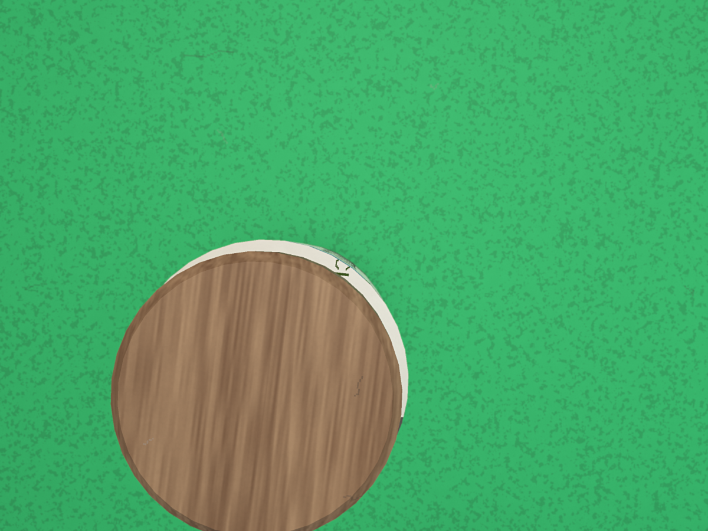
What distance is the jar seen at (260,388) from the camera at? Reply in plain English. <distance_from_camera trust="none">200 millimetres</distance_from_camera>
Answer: The camera sees the jar seen at (260,388) at a depth of 148 millimetres.
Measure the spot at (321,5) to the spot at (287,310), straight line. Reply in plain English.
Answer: The segment joining the spot at (321,5) and the spot at (287,310) has a length of 148 millimetres.
